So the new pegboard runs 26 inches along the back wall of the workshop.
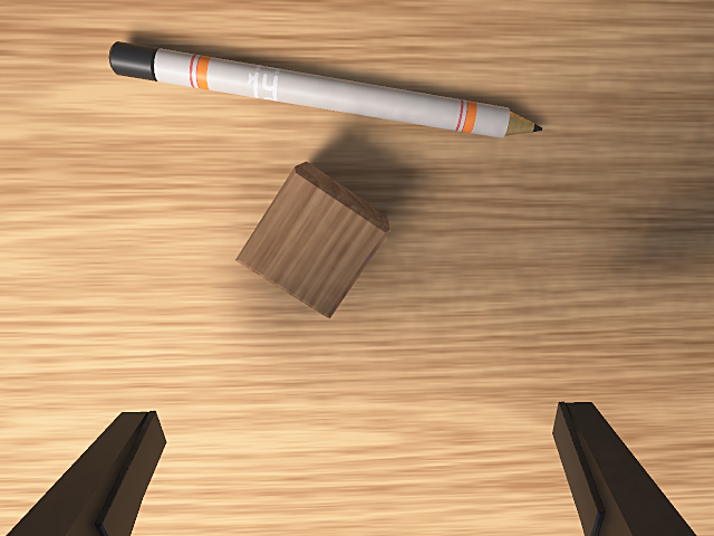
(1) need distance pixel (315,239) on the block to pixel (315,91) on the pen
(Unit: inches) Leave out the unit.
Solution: 2
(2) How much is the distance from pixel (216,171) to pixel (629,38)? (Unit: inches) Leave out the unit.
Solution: 5
